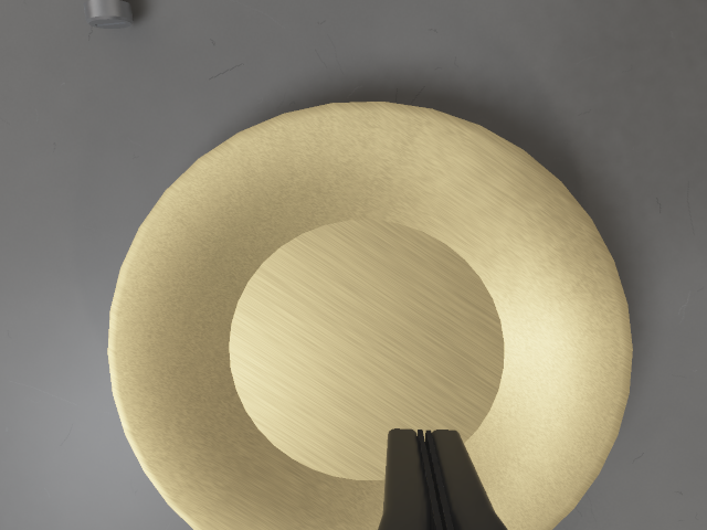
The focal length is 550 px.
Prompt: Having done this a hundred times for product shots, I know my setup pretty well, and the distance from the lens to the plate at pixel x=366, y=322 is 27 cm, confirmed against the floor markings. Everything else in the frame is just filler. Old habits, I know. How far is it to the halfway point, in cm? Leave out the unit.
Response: 13.5

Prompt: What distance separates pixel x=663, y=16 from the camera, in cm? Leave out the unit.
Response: 24

